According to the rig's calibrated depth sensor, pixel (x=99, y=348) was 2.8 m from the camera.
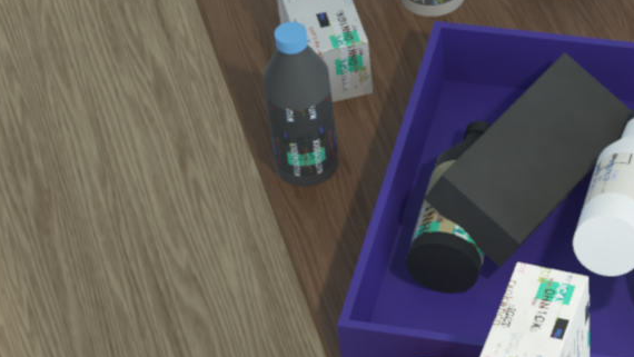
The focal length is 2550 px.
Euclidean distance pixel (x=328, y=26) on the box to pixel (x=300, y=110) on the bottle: 0.13 m
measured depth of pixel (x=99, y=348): 2.8 m
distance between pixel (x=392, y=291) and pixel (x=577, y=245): 0.19 m
